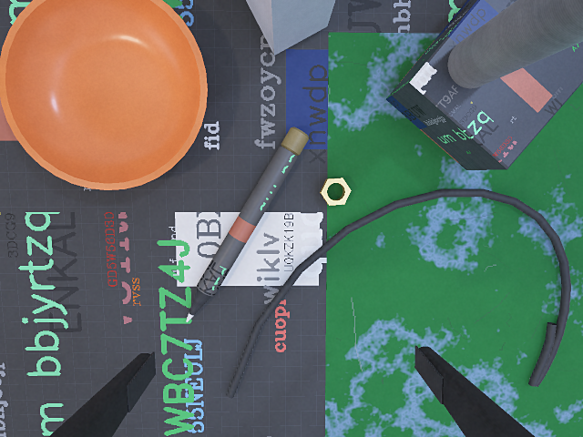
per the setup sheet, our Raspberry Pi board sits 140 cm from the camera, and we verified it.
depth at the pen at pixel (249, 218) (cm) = 18
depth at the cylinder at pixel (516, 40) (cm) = 11
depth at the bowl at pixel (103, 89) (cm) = 18
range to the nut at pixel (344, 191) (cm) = 19
